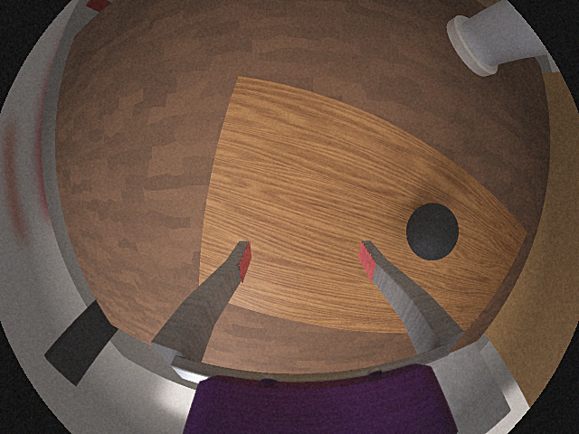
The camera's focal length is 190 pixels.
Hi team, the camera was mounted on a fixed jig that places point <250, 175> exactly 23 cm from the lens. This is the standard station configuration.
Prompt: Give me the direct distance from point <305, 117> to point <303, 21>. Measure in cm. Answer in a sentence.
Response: The straight-line distance between point <305, 117> and point <303, 21> is 14.8 centimeters.

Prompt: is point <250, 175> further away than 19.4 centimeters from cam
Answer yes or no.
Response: Yes

